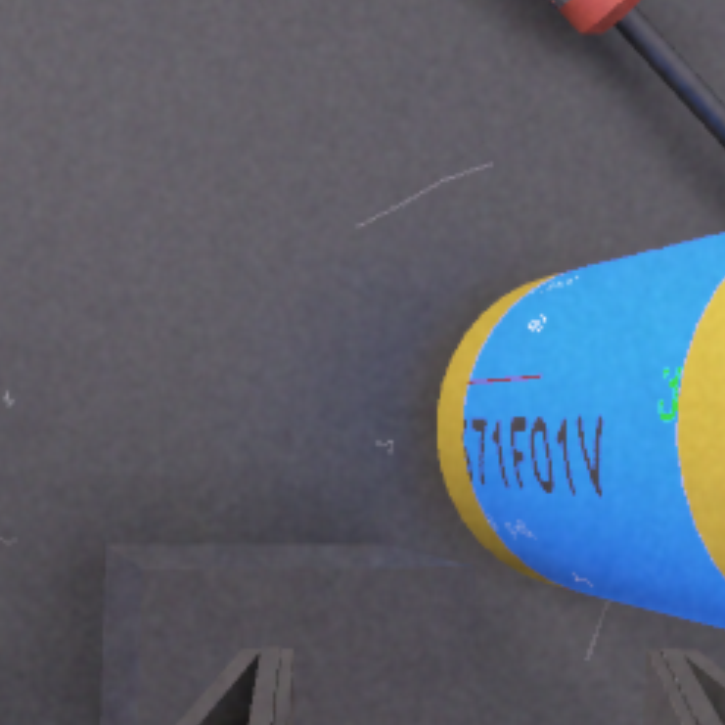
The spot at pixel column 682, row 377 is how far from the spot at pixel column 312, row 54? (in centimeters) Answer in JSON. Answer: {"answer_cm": 12}
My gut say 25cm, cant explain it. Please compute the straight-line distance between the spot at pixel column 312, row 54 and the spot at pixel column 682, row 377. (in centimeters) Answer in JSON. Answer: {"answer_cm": 12}
